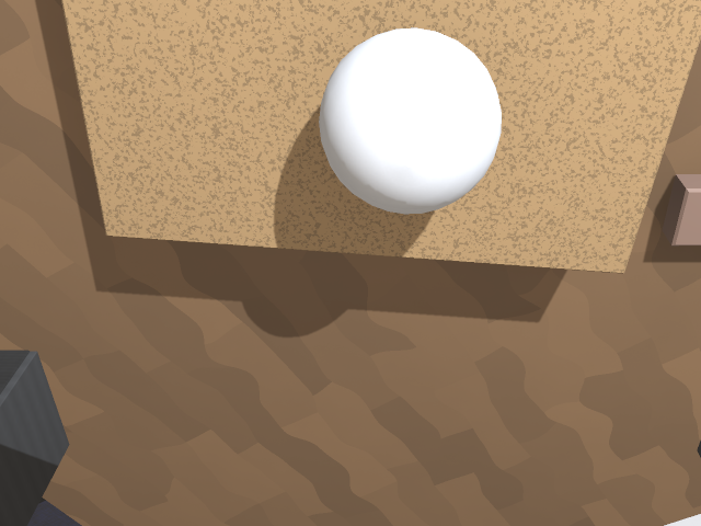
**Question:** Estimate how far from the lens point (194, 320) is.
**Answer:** 35.4 centimeters.

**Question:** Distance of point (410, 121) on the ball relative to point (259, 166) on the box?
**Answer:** 8.5 centimeters.

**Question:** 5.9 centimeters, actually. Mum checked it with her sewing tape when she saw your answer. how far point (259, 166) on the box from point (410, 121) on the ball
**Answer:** 5.9 centimeters.

